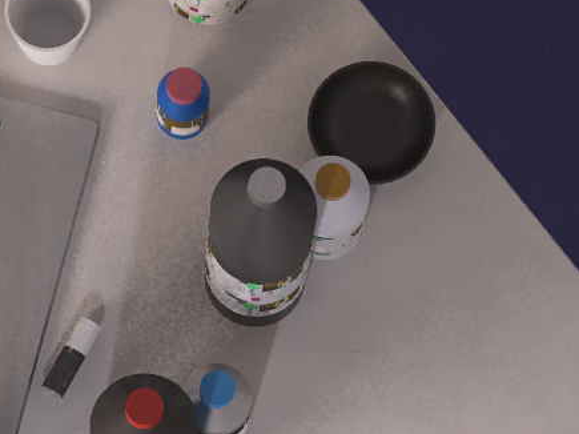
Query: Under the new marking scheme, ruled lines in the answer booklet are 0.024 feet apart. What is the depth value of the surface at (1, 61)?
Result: ~11.9 feet.
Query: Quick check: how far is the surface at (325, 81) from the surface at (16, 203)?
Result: ~1 foot.
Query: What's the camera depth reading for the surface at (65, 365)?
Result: ~11.6 feet.
